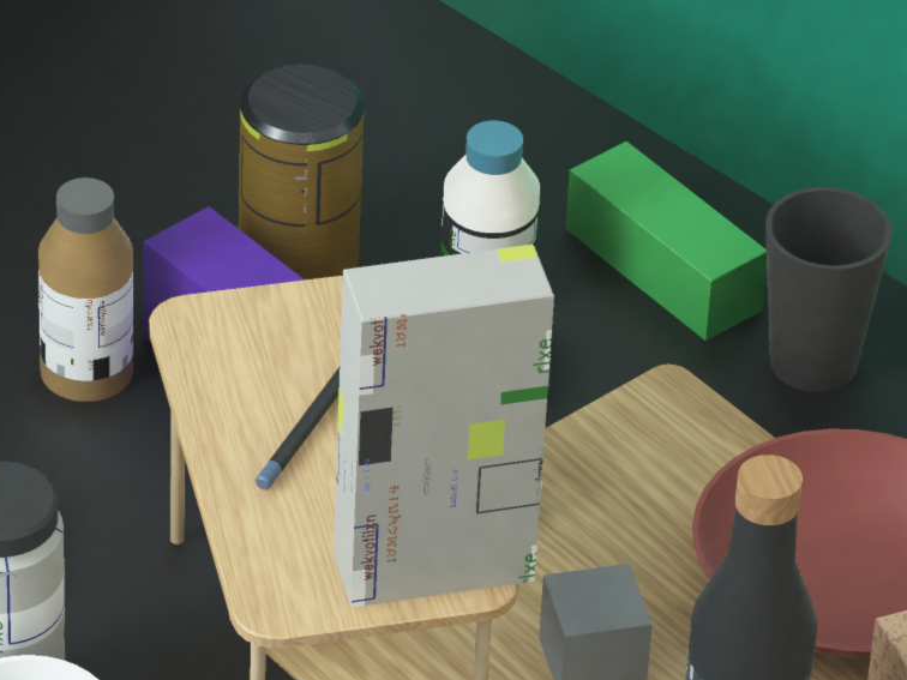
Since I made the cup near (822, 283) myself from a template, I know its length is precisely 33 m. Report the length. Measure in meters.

Roughly 0.11 m. The 33 m figure must have the wrong number or unit.

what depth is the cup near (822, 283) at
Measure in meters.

2.86 m

